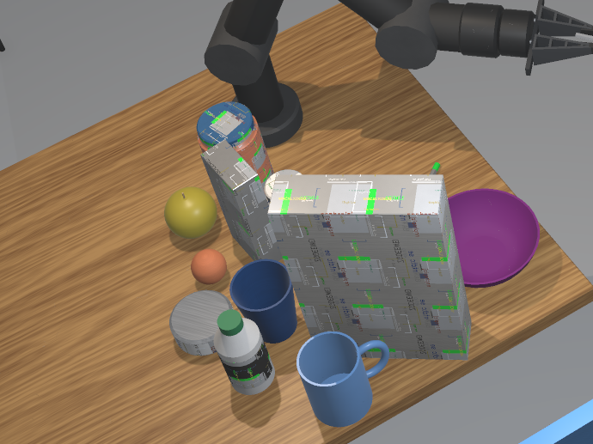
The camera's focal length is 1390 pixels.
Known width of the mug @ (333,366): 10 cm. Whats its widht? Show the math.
True span ≈ 10.0 cm, as given
No estimate is needed, so the answer is 10.0 cm.
